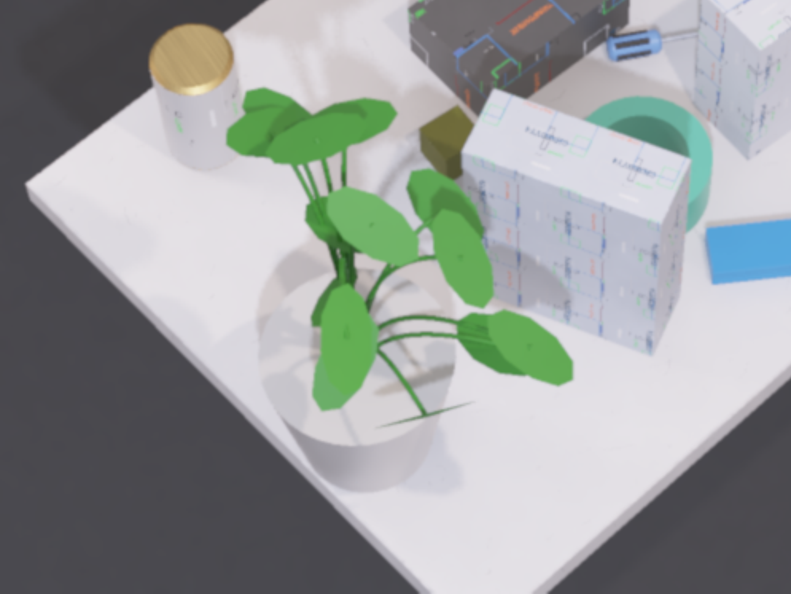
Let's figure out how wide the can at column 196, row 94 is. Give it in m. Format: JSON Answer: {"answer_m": 0.06}
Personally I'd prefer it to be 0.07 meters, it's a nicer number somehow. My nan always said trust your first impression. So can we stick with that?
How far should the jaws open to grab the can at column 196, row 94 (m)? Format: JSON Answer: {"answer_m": 0.06}
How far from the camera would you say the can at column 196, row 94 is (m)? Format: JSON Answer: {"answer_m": 2.27}
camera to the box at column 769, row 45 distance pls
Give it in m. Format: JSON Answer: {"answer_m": 2.23}
